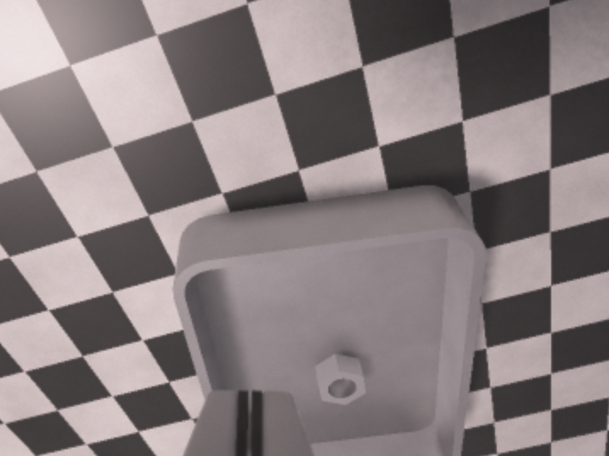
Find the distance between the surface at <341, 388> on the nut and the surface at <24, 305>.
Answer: 18.1 cm
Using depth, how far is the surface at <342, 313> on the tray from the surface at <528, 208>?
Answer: 10.6 cm
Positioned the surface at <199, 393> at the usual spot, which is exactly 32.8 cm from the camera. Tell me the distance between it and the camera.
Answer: 32.8 cm
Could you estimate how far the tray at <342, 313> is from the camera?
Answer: 29.9 cm
